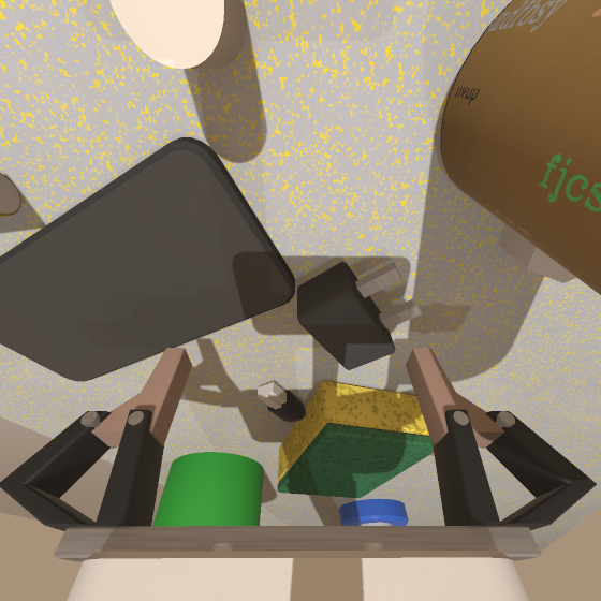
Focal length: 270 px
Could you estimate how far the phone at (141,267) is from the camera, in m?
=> 0.102 meters.
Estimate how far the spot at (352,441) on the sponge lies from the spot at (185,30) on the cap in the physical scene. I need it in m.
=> 0.169 meters.
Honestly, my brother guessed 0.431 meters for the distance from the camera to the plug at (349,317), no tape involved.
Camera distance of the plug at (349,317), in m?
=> 0.1 meters.
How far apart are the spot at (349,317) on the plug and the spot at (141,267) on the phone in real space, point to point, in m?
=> 0.08 meters.
